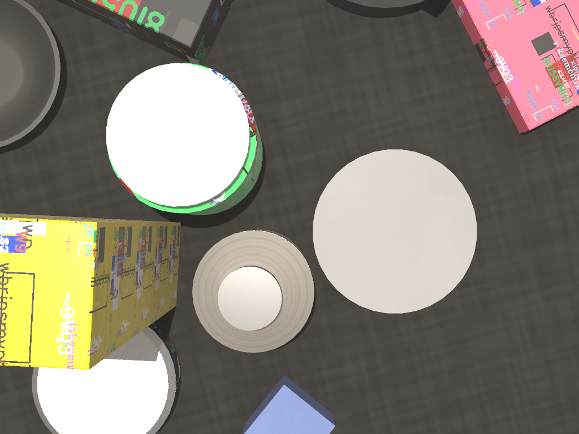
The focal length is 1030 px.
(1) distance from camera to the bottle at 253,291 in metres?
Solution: 0.48 m
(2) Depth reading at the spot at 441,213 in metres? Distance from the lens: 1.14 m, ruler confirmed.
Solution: 1.14 m
